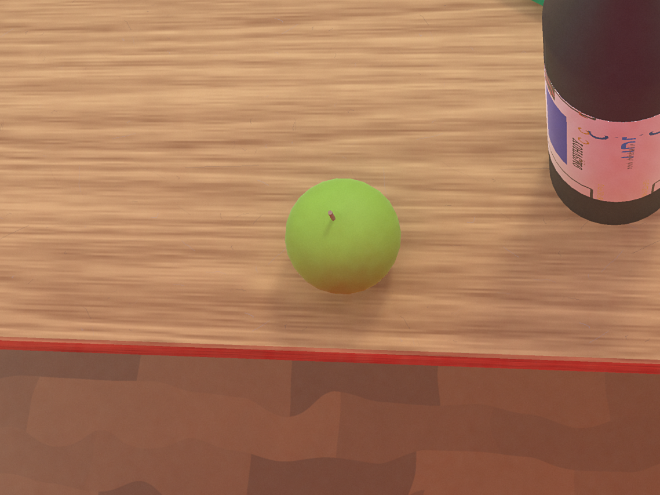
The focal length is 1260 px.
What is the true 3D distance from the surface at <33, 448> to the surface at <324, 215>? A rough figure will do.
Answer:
99 centimeters.
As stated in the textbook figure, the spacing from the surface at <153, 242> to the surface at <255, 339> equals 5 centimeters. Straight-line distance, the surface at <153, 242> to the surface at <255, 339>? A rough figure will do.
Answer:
5 centimeters.
